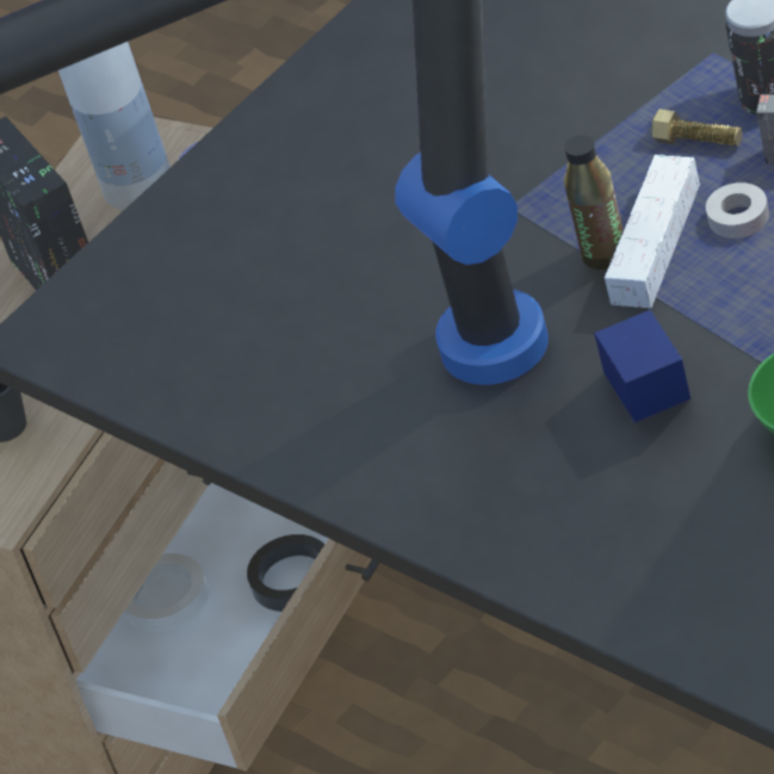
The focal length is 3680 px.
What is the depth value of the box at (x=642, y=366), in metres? I'd estimate 3.55 meters.
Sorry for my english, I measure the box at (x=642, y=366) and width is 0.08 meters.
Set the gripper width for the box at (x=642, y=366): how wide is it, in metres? That's given as 0.08 meters.
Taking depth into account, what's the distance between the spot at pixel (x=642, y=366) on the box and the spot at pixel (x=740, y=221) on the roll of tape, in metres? Straight line: 0.28 meters.
